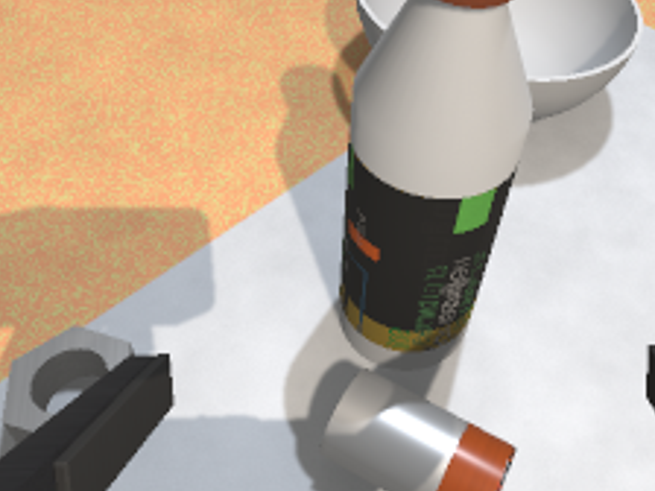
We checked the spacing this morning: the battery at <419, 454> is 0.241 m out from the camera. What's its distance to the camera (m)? 0.241 m.
